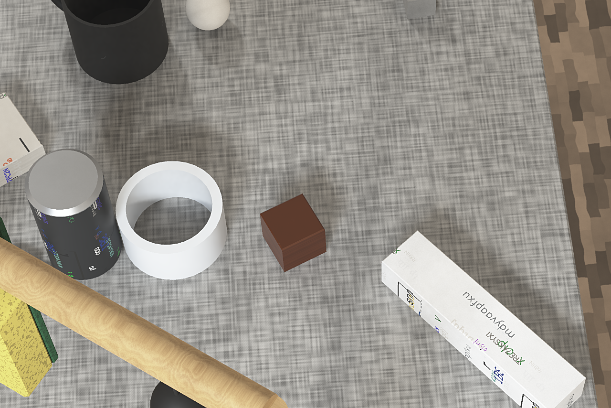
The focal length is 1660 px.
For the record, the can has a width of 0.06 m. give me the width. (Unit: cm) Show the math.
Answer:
Actual size = 6.0 cm (given)
No estimate is needed, so the answer is 6.0 cm.
